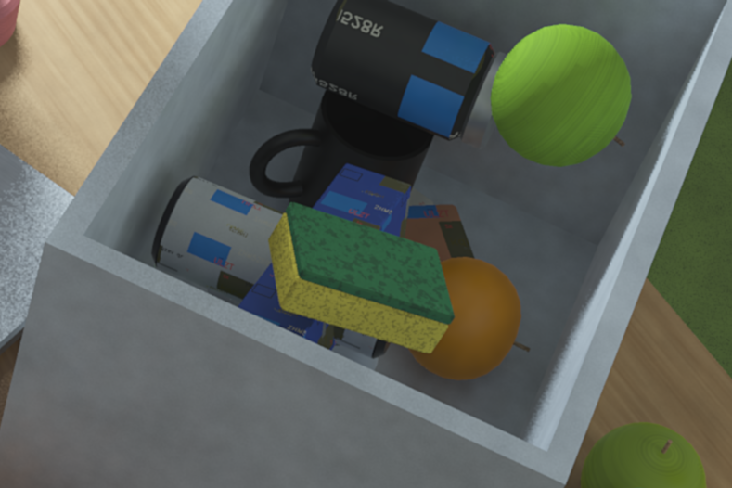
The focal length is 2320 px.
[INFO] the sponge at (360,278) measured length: 95 millimeters
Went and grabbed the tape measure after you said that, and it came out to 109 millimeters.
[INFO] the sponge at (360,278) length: 109 millimeters
